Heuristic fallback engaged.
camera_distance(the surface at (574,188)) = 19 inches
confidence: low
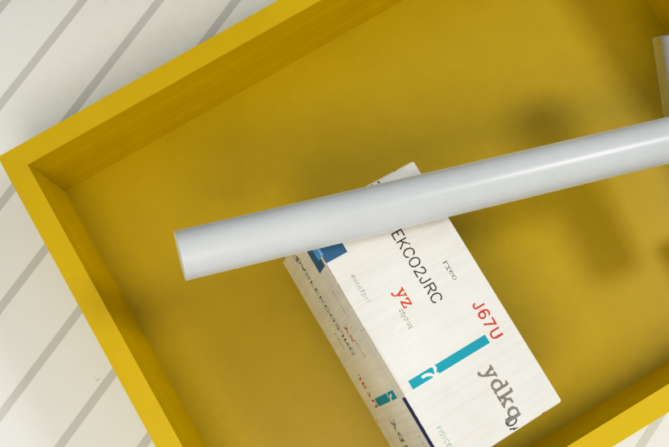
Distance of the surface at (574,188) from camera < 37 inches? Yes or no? Yes.
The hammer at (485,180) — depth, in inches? Around 20 inches.
